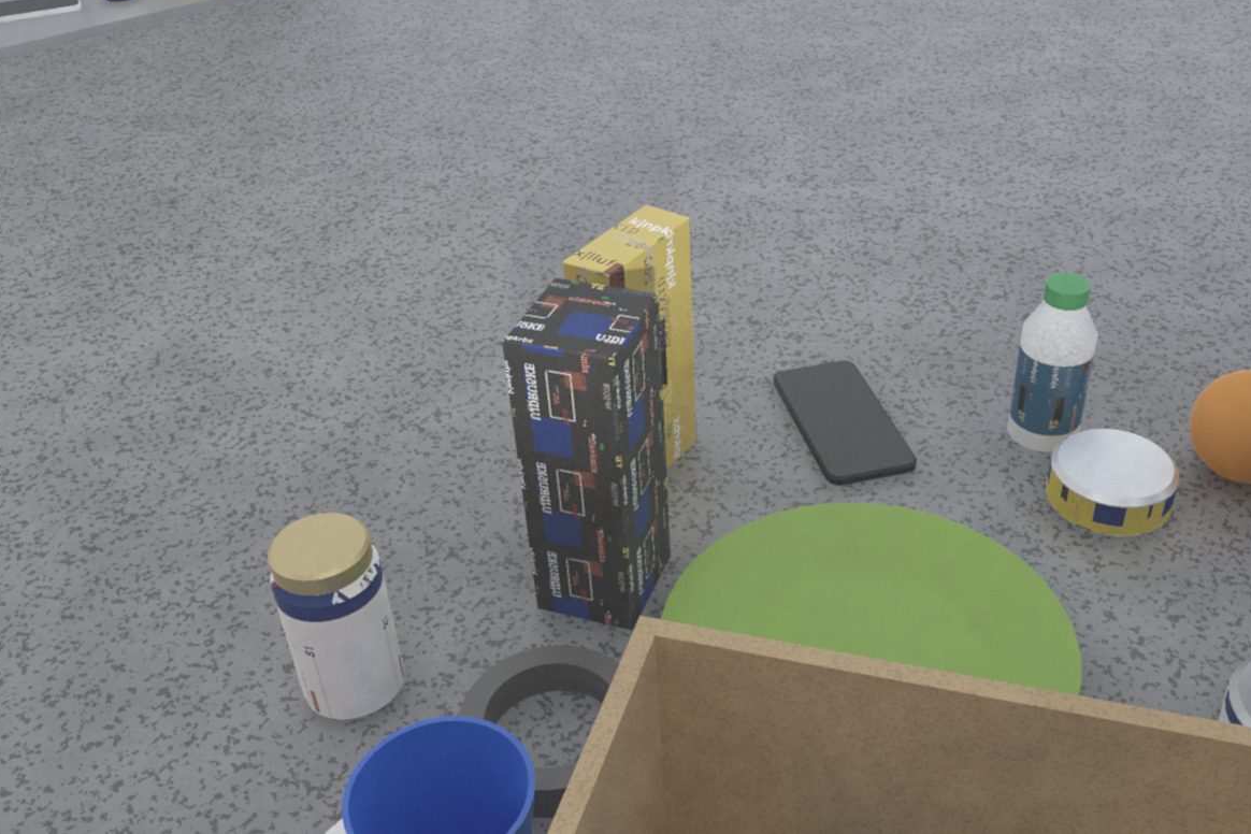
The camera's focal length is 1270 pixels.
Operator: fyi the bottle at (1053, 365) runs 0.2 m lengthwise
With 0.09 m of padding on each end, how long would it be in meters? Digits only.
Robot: 0.38
